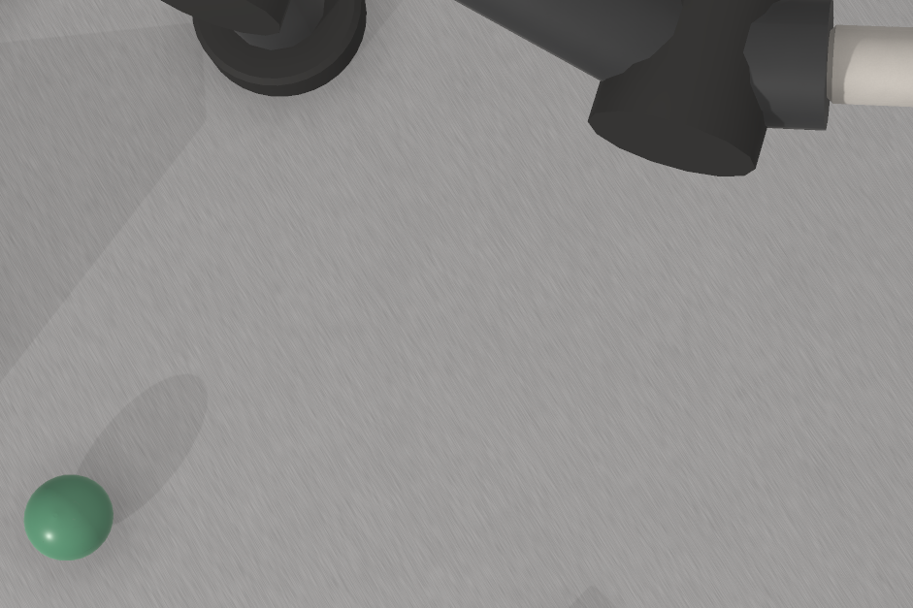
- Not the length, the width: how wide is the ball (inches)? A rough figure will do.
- 2 inches
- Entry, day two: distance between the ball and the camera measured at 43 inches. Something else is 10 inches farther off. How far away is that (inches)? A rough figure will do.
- 53 inches
